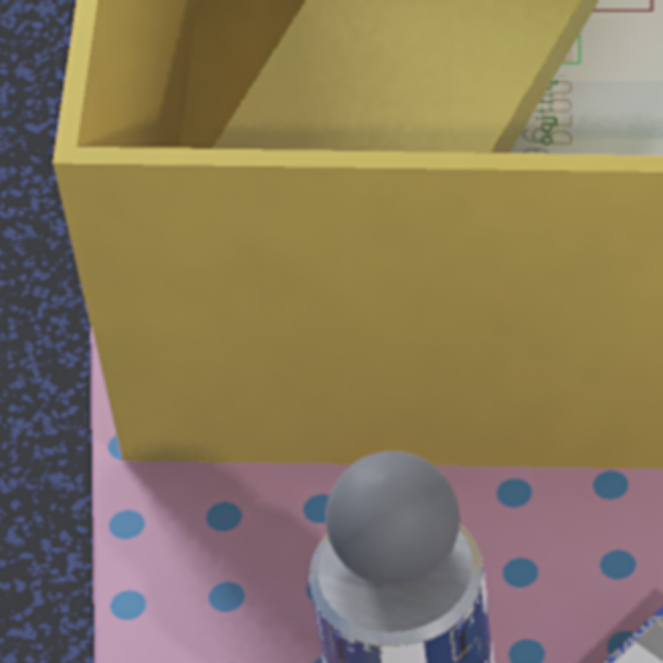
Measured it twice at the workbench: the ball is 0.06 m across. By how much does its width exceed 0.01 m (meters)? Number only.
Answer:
0.05
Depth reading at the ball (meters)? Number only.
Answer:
1.94
